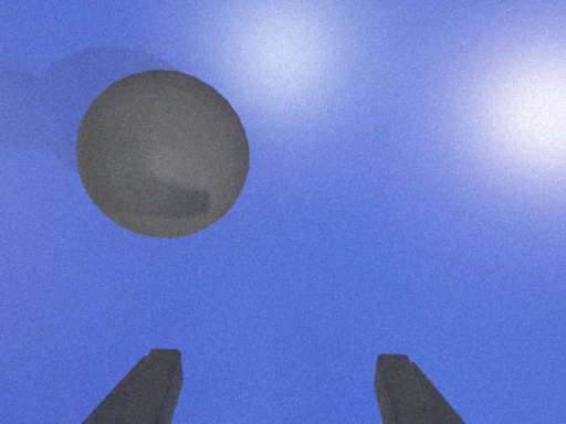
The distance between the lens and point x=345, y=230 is 21.8 cm.
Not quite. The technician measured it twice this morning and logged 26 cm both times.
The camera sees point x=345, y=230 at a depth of 26 cm.
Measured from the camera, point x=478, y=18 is 21.2 cm away.
